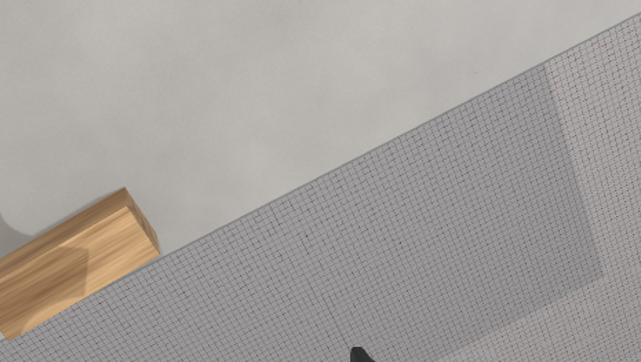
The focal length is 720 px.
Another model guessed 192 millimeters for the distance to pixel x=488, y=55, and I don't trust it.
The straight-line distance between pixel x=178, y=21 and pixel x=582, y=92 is 1255 millimeters.
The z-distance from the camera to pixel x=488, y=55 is 293 millimeters.
